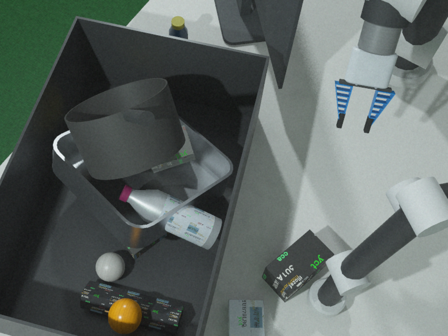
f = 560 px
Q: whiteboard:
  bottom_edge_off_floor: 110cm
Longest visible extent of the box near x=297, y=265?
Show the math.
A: Distance from the camera ≈ 108.2 cm
Edge pixels: (271, 287), (322, 242)
Apparent size = √((322 − 271)² + (287 − 242)²) = 68 px
True size = distance from the camera × apparent size / focal length = 108.2 × 68 / 560 = 13.1 cm
